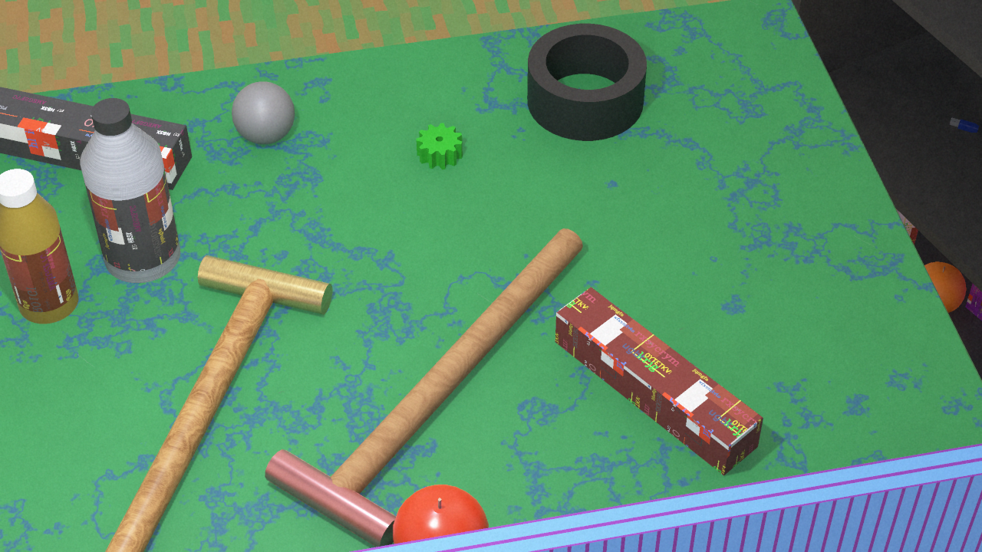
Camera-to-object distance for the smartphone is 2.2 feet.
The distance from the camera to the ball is 5.1 feet.
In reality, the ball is 0.2 feet wide.
